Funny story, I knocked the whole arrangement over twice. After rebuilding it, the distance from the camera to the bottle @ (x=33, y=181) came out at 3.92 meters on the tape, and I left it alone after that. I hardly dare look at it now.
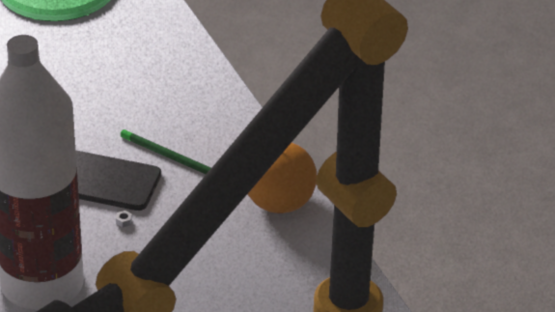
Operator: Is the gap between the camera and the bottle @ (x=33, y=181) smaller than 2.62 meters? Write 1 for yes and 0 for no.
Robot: 0
